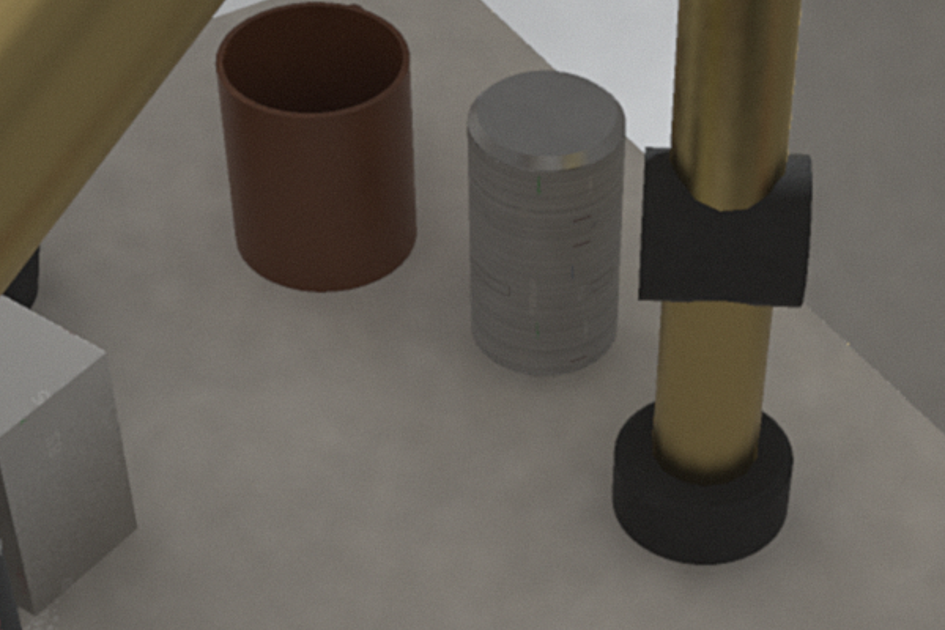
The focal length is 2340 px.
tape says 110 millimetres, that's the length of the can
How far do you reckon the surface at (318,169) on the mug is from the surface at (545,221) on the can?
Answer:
97 millimetres
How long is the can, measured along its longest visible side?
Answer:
110 millimetres
